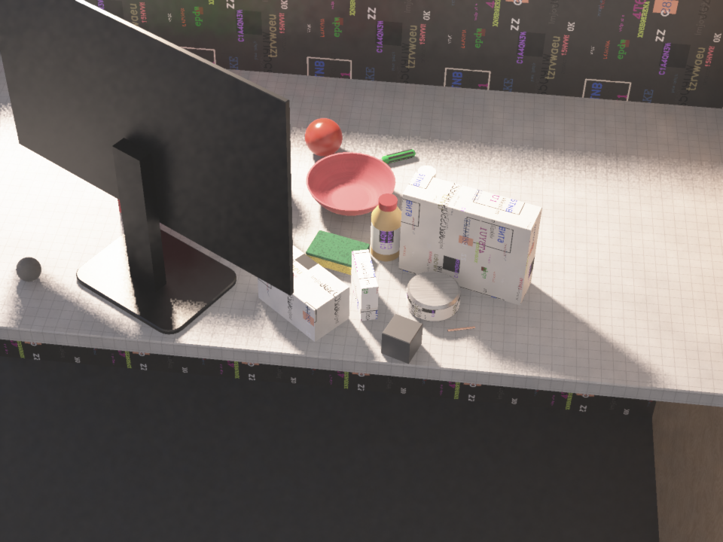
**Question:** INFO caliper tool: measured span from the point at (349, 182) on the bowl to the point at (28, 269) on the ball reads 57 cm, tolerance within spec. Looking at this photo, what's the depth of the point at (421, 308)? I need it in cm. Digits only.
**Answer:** 211

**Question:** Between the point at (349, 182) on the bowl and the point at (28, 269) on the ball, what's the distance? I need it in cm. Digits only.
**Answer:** 57

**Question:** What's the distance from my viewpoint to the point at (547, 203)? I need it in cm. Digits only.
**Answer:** 234

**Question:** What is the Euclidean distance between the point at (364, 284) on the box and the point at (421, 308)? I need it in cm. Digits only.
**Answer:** 10

